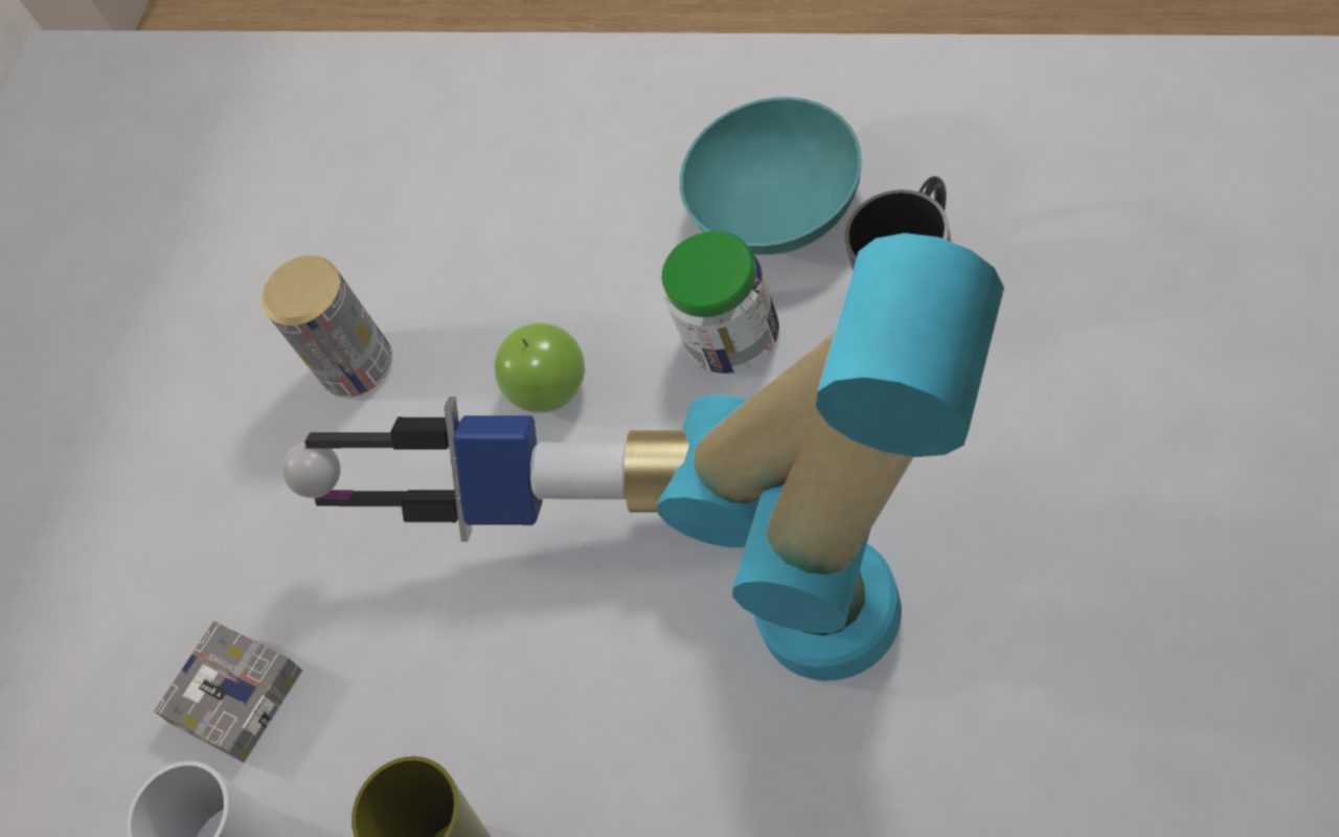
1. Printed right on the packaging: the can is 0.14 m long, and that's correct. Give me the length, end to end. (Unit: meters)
0.14
